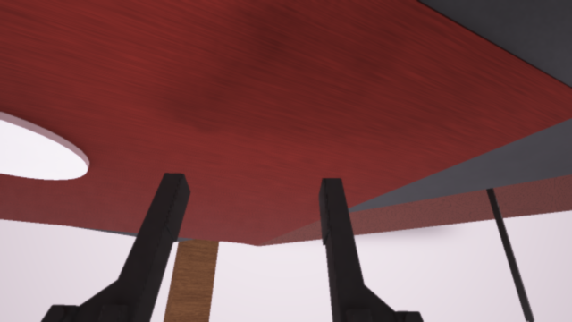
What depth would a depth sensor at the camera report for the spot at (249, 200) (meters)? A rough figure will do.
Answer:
0.25
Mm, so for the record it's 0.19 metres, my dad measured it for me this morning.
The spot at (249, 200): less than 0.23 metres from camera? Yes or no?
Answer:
yes
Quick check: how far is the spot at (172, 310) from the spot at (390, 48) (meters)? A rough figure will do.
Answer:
1.14
